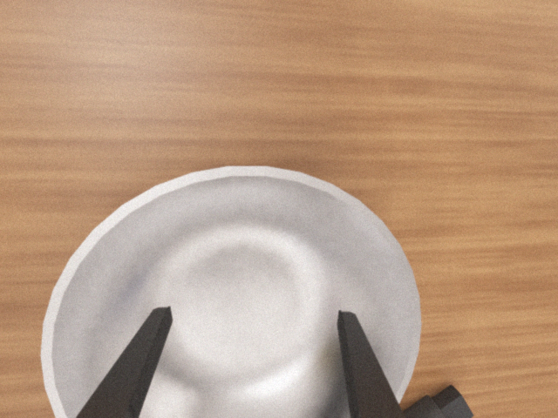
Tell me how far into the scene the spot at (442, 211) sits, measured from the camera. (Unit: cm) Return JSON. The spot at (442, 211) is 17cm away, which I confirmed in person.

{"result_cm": 17}

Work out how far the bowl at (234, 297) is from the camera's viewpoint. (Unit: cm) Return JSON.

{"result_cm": 15.7}

